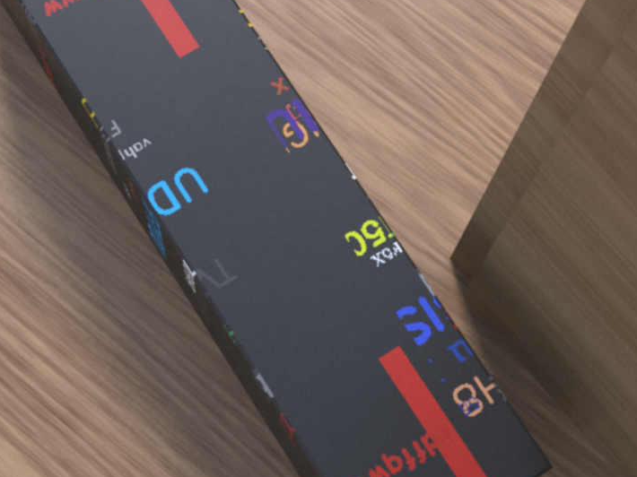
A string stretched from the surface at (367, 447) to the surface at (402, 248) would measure 4.3 centimeters.
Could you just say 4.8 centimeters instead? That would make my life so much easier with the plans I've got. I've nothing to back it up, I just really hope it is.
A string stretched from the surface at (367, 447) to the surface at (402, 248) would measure 4.3 centimeters.
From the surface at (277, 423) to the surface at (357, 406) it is 2.3 centimeters.
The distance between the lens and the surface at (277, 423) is 30.8 centimeters.
